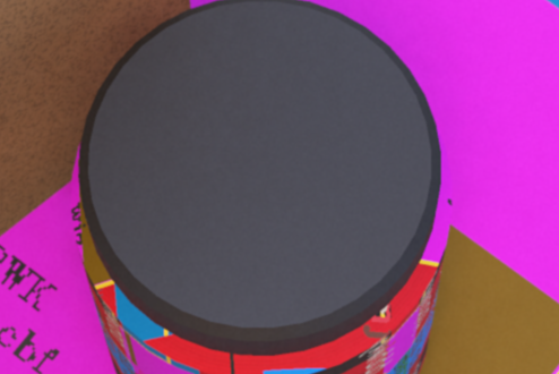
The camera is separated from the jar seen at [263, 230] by 0.475 m.
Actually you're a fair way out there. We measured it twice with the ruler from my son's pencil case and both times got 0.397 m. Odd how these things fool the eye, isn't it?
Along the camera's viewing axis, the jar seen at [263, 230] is 0.397 m out.
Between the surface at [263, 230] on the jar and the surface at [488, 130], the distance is 0.116 m.
